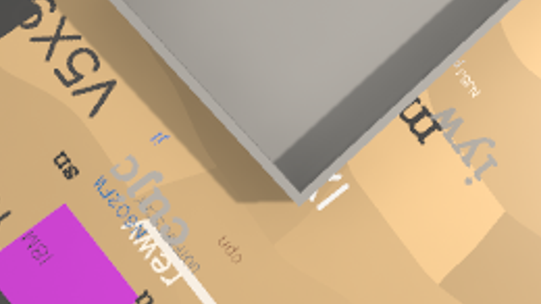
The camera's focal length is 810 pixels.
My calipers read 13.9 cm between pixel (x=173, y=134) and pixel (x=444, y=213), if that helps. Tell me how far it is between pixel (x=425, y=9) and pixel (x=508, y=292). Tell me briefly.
Straight line: 15 cm.
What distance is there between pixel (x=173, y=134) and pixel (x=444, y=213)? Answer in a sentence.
It's 13.9 cm, as stated.
